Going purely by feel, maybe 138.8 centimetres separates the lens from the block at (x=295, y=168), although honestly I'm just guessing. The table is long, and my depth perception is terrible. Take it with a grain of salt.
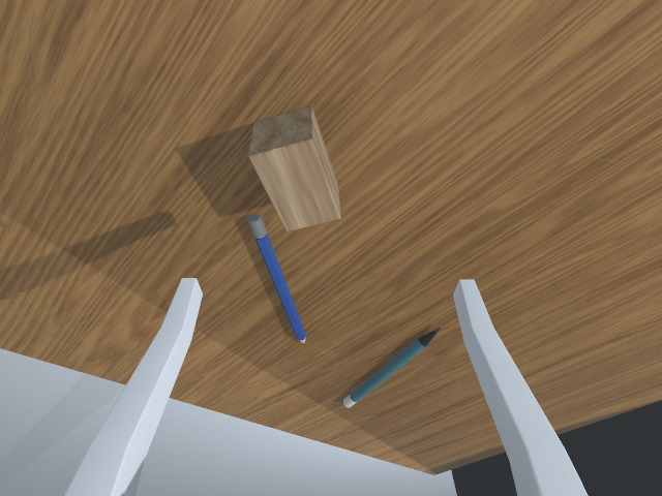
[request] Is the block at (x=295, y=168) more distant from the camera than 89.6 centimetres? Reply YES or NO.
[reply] NO.
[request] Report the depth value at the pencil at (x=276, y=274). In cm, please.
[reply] 26.9
